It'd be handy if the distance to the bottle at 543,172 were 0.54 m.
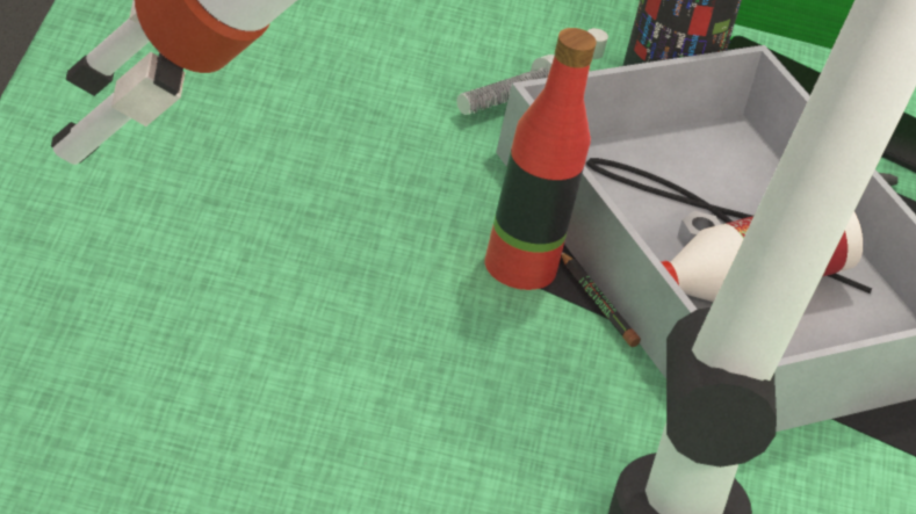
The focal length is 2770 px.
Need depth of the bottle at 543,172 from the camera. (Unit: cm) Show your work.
Actual span ≈ 5.9 cm
Edges: (511, 149), (583, 167)
Span in pixels = sqrt((583 - 511)^2 + (167 - 149)^2) = 74 px
Distance = focal length * actual span / span in pixels = 2770 * 5.9 / 74 = 220.9 cm
